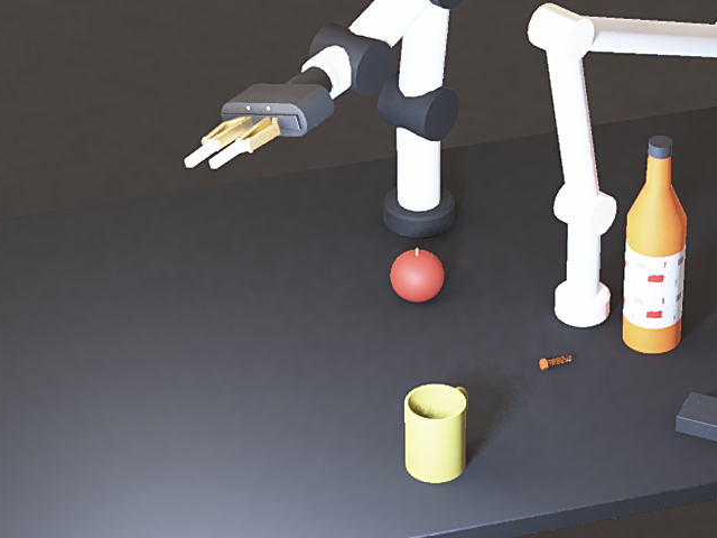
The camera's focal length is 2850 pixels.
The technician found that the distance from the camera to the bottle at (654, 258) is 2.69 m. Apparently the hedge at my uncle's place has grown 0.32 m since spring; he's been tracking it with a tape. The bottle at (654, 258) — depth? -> 2.69 m
